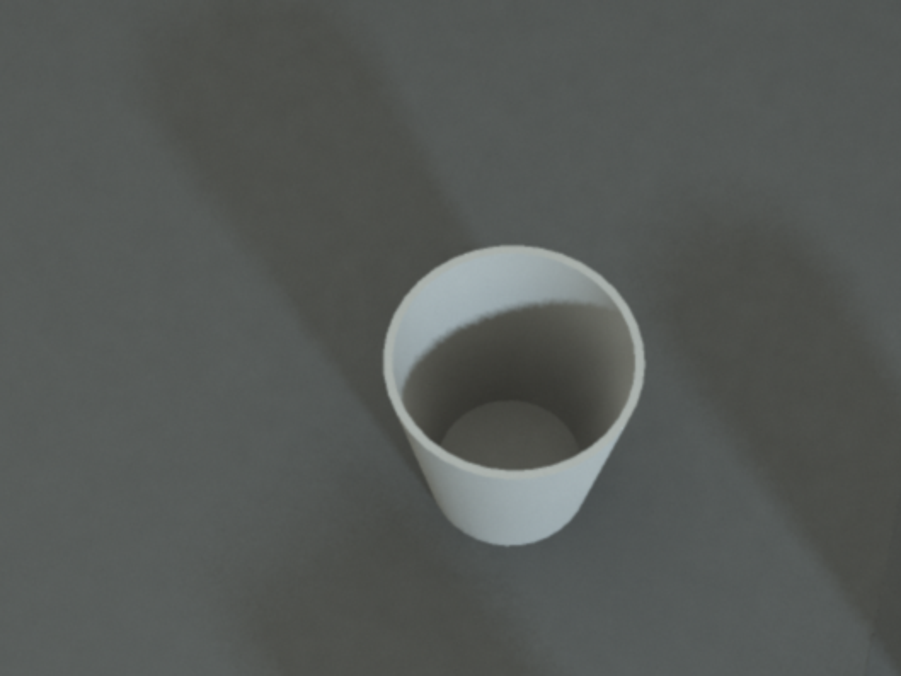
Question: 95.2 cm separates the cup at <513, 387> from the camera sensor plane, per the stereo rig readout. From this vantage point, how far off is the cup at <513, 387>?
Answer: 95.2 cm.

